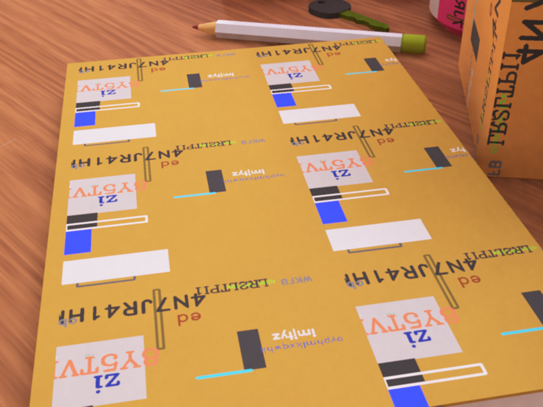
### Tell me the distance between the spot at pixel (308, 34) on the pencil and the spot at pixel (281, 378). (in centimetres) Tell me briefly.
It's about 22.6 cm.

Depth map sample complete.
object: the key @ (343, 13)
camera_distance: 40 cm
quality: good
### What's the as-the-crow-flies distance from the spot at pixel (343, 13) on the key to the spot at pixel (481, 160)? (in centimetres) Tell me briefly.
It comes to 15.9 cm.

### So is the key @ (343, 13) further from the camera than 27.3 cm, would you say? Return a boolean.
true

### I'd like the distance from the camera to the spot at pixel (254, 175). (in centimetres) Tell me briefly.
The depth is 24.8 cm.

